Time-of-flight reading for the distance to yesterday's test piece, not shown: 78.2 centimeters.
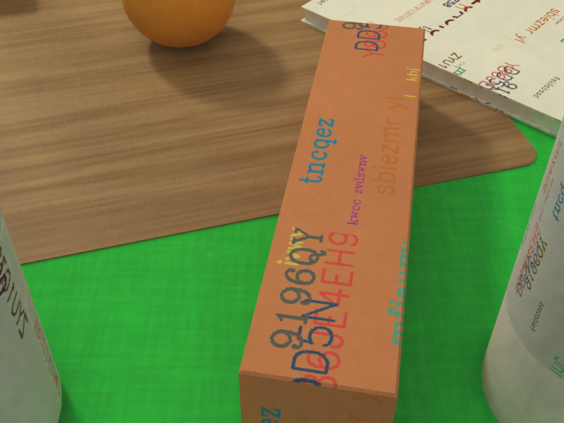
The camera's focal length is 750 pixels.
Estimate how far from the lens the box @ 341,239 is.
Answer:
about 24.8 centimeters
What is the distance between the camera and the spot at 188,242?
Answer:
about 30.1 centimeters
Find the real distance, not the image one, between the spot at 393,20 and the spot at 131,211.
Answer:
about 18.6 centimeters
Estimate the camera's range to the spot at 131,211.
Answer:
about 31.3 centimeters
